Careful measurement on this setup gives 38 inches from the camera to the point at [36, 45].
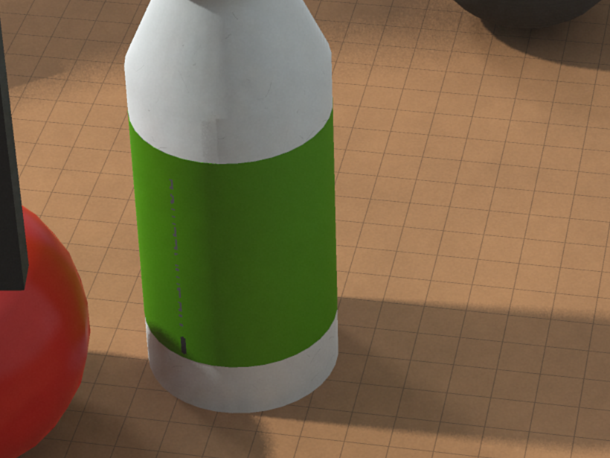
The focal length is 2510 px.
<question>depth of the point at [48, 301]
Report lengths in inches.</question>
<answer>29</answer>
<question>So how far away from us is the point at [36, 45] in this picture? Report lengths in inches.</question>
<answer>38</answer>
